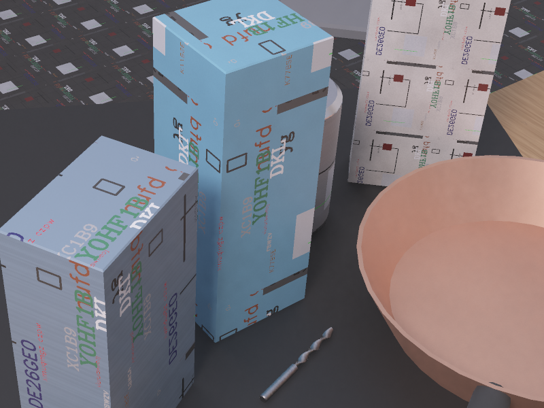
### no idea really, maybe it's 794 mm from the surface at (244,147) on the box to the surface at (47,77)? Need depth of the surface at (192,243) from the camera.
Around 547 mm.

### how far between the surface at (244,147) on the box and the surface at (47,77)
Around 2132 mm.

